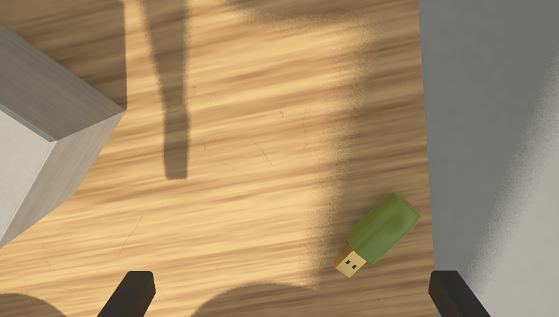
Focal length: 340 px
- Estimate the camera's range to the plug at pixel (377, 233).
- around 133 millimetres
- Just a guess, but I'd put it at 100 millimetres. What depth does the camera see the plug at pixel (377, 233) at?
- around 133 millimetres
